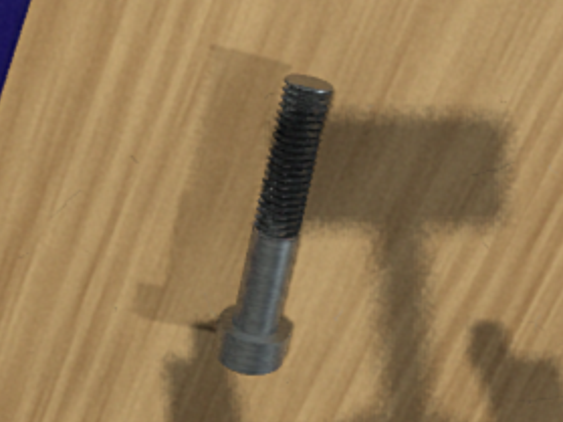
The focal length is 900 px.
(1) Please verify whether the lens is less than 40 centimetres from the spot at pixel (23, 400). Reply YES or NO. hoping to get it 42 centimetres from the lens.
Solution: YES.
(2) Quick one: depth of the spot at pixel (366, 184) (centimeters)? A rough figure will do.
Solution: 30 centimetres.
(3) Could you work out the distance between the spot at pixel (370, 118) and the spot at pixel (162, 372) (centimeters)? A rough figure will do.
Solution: 12 centimetres.
